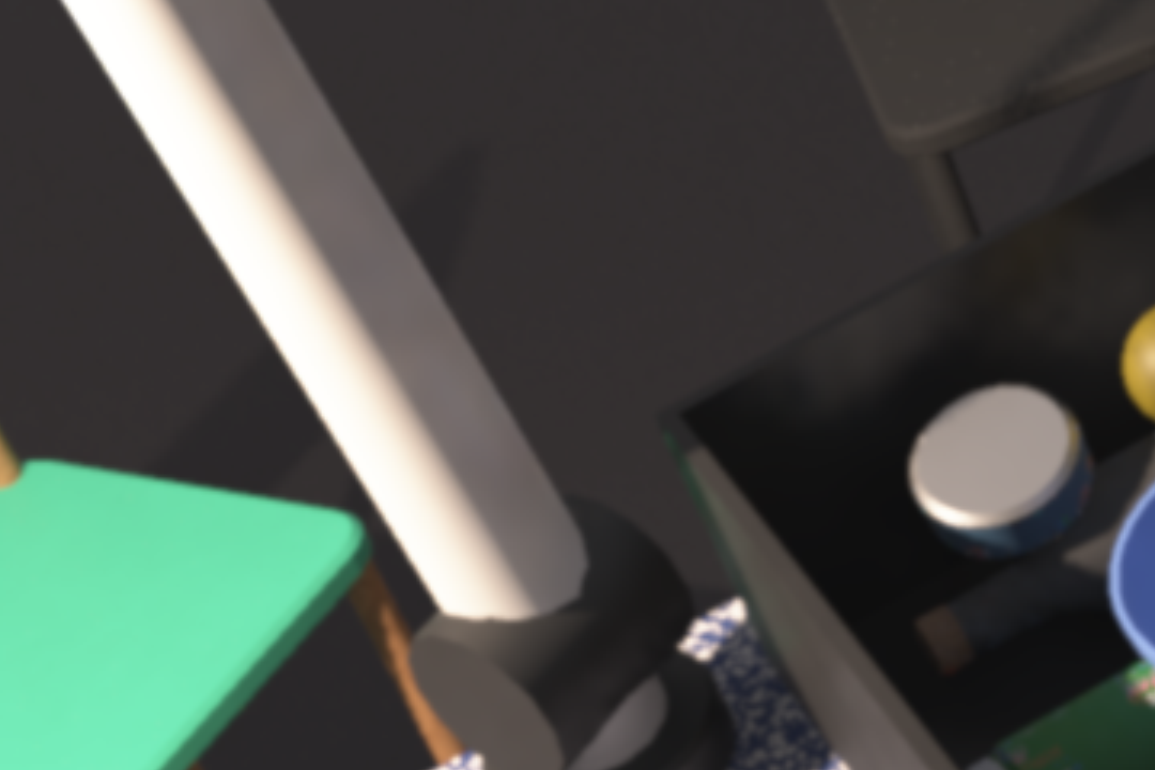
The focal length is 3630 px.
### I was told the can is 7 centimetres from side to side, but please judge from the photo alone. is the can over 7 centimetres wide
yep

